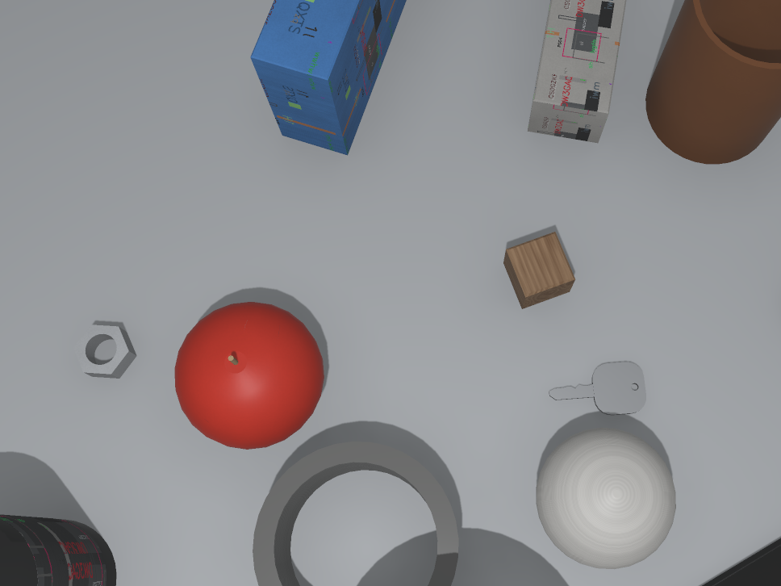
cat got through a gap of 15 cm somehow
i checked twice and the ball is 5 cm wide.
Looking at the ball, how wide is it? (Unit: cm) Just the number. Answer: 5
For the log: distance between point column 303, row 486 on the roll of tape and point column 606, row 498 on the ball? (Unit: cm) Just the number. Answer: 11
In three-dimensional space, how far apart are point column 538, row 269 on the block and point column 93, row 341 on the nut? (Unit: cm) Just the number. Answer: 19
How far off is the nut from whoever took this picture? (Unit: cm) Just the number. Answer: 40
